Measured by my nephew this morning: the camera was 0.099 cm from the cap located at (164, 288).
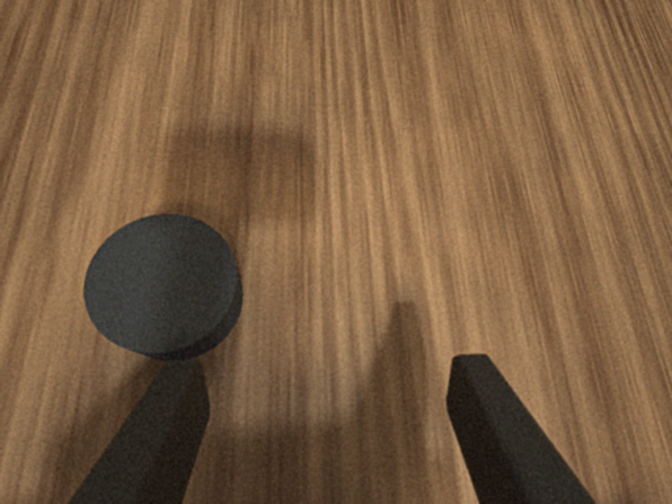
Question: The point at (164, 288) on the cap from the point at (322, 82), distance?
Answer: around 0.099 meters

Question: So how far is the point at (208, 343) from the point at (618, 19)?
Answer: around 0.232 meters

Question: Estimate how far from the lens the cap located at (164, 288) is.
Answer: I think there's been a mix-up: it looks like 0.099 meters, not 0.099 cm.

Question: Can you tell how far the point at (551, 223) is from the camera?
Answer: around 0.144 meters

